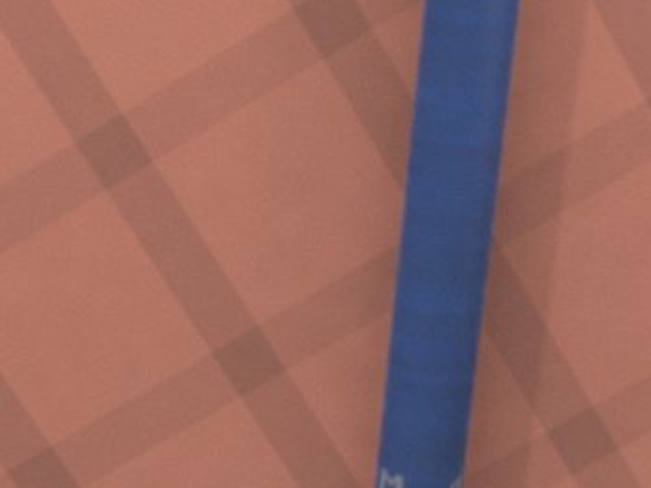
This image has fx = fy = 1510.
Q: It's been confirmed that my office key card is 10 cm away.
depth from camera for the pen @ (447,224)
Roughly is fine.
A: Roughly 15 cm from the viewpoint.
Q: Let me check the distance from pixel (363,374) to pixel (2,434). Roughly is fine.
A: roughly 4 cm
